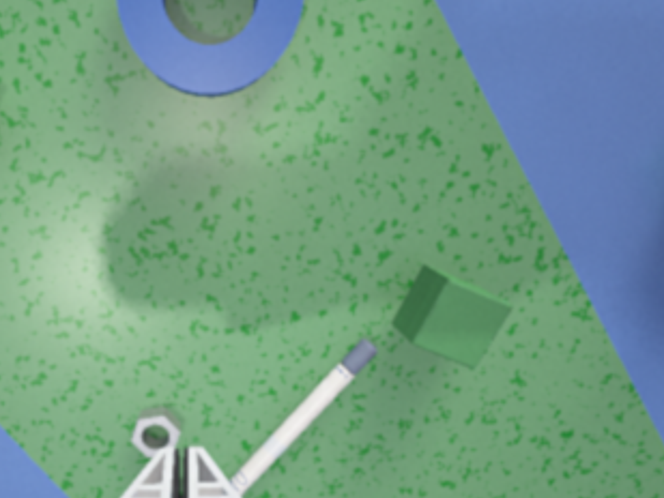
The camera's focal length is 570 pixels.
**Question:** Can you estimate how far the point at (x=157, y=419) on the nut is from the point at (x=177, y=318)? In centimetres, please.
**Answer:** 4.5 centimetres.

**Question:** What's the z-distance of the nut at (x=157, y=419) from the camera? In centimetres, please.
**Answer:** 23.2 centimetres.

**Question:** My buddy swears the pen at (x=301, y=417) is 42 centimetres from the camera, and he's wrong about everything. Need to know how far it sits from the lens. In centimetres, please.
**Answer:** 24.8 centimetres.

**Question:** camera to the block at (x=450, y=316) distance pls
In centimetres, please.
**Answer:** 23.1 centimetres.

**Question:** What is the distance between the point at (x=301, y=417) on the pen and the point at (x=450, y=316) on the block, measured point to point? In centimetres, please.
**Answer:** 7.5 centimetres.

